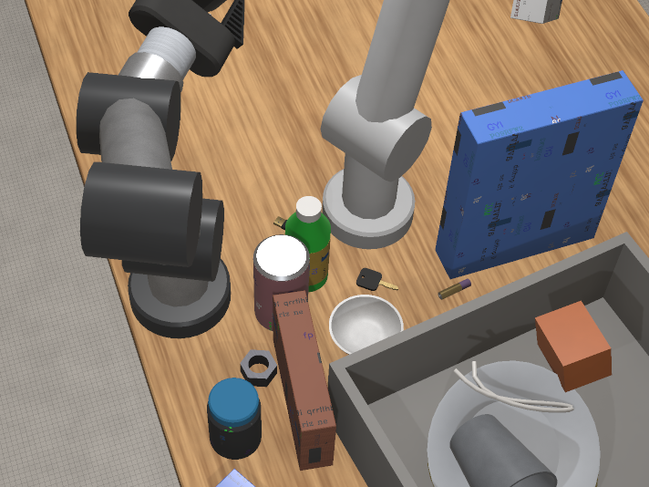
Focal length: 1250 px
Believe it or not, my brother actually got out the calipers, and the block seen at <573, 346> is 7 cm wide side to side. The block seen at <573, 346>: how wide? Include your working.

Physical size ≈ 7.0 cm, as given
No estimate is needed, so the answer is 7.0 cm.
